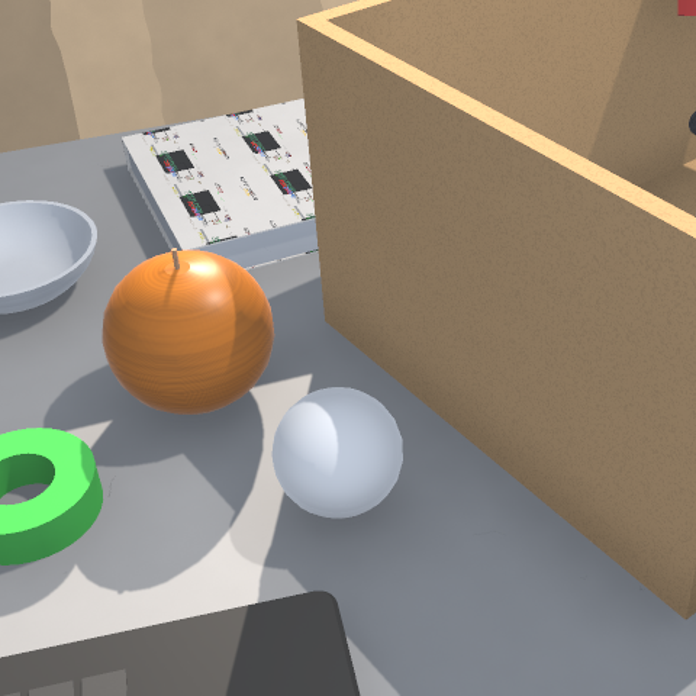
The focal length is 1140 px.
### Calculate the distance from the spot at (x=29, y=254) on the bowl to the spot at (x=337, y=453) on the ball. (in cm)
roughly 30 centimeters

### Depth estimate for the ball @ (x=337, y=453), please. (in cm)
roughly 47 centimeters

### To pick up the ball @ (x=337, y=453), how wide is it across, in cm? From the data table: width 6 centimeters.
6 centimeters

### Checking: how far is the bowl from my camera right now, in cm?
roughly 74 centimeters

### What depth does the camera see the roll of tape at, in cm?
roughly 53 centimeters

